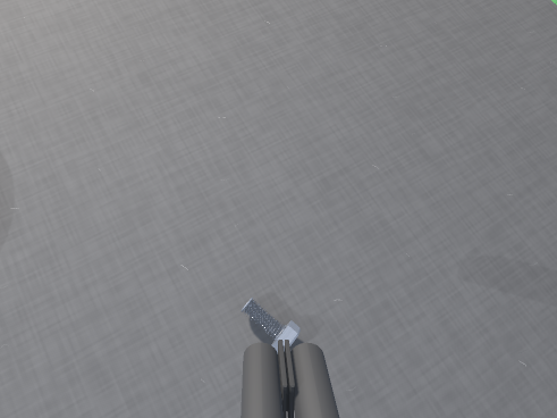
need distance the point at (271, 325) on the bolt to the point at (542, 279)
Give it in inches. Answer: 7.9 in.
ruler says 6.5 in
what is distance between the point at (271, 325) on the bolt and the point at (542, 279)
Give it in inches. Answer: 6.5 in.
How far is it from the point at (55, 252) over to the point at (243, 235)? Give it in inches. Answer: 4.1 in.
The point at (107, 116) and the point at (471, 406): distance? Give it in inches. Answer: 10.5 in.
